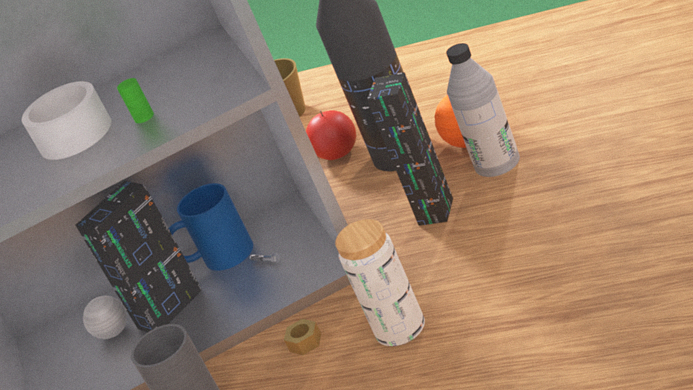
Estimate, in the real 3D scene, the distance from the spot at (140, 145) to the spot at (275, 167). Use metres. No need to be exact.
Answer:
0.3 metres
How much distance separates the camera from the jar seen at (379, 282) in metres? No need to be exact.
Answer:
1.4 metres
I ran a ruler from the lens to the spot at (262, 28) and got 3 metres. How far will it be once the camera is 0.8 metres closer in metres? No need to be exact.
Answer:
2.2 metres
